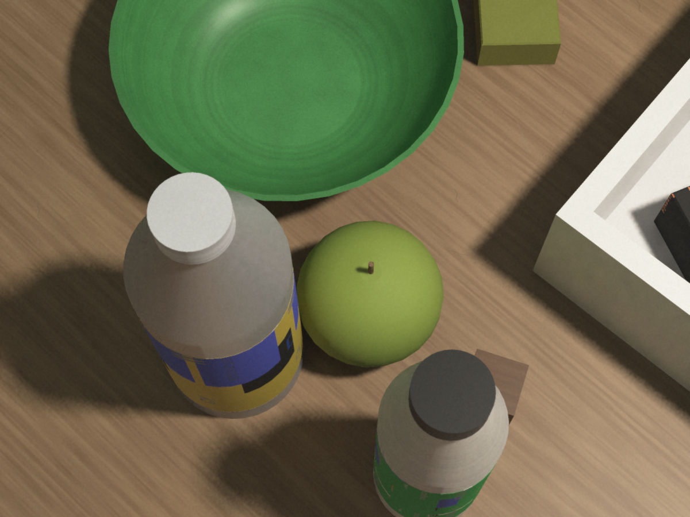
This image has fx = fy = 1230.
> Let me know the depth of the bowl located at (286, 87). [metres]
0.646
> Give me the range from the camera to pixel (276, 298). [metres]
0.474
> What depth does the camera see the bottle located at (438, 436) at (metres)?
0.432
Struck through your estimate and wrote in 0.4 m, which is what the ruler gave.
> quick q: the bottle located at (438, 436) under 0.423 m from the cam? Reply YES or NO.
YES
